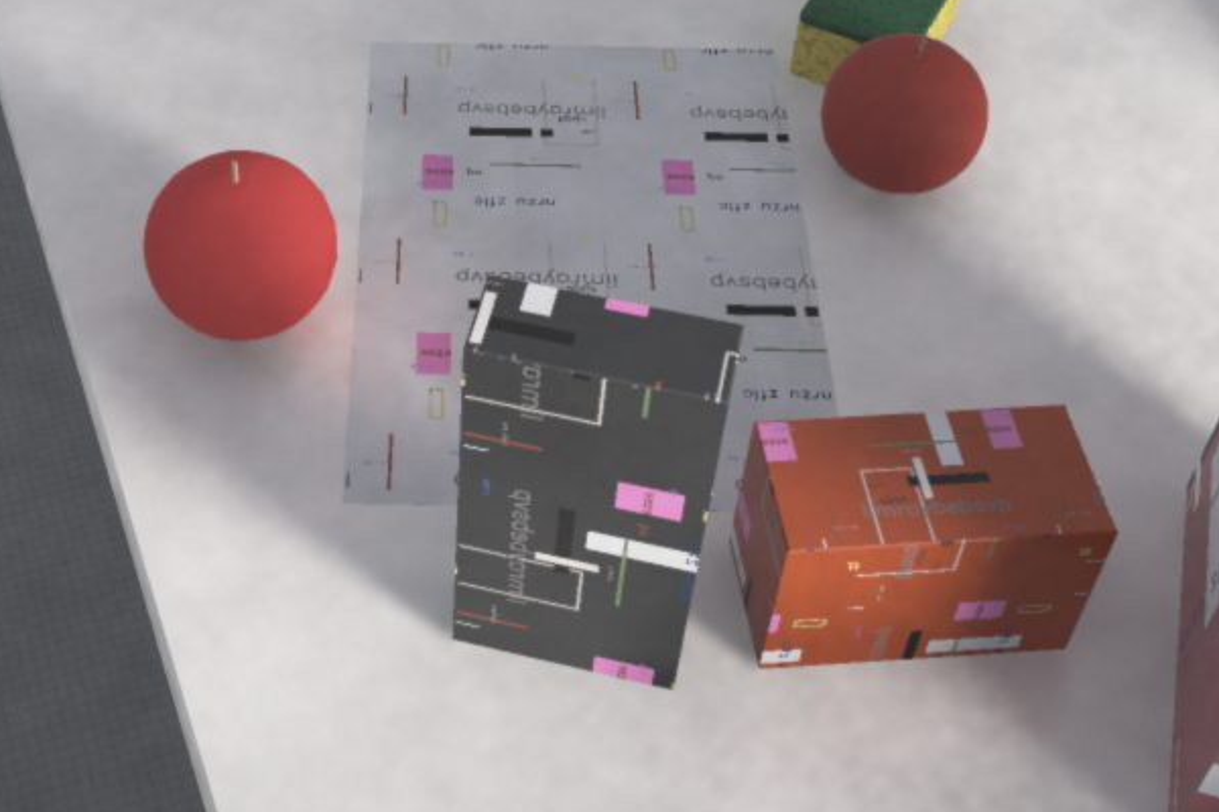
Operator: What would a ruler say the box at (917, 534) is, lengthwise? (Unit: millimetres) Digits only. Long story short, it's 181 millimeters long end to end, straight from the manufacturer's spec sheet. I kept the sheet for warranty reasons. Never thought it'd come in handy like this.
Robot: 181
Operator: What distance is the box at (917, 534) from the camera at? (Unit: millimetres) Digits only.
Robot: 868
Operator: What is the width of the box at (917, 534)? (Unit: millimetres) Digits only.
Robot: 122
